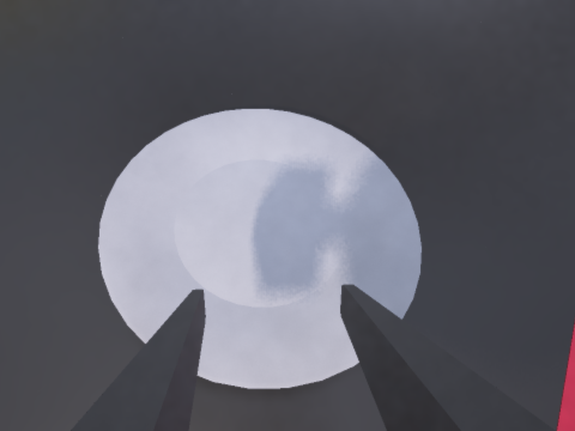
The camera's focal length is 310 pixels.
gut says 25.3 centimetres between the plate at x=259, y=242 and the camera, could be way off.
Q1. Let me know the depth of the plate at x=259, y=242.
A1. Somewhere near 24.7 centimetres.

